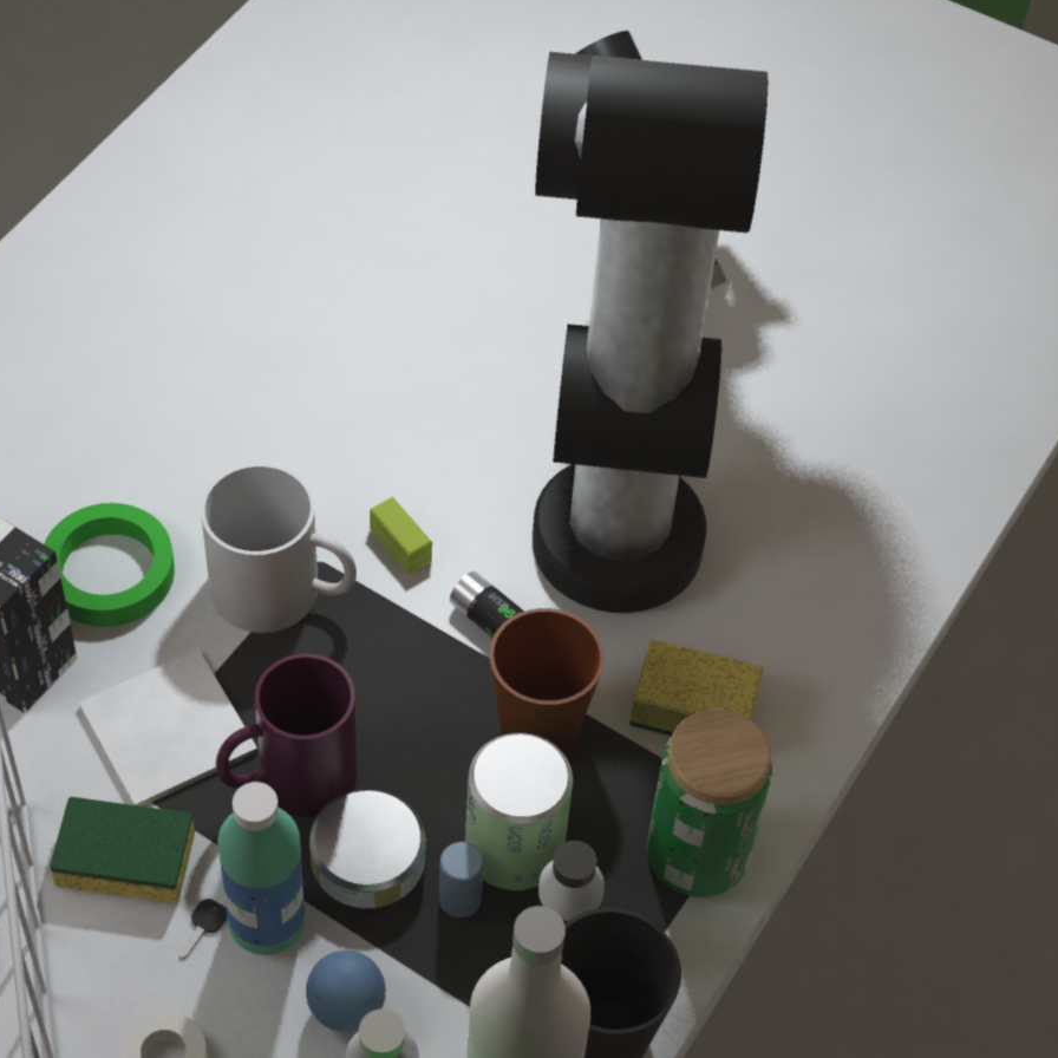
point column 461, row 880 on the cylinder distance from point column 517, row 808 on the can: 0.2 ft.
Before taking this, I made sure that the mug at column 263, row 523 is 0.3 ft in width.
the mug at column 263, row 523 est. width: 0.3 ft.
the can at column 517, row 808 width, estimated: 0.2 ft.
